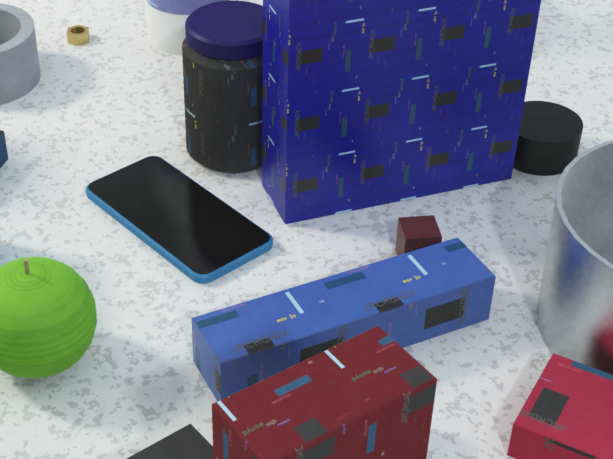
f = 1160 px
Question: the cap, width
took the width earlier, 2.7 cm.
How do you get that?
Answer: Physical size ≈ 2.7 cm (from the question)
There's nothing to calculate: the width is 2.7 cm.
